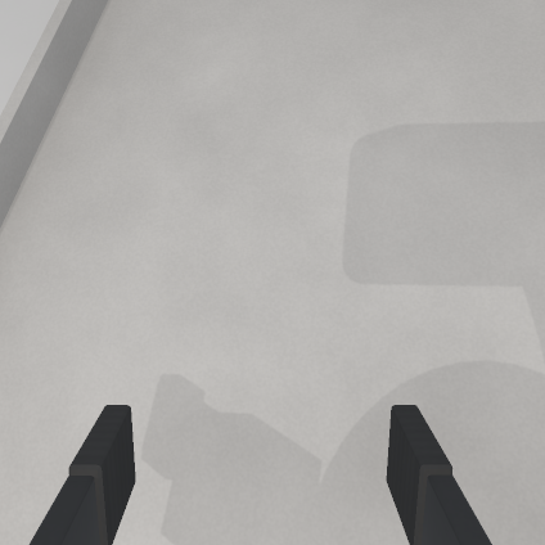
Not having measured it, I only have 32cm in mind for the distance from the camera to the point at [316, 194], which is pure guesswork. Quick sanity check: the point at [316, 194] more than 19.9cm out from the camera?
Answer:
no
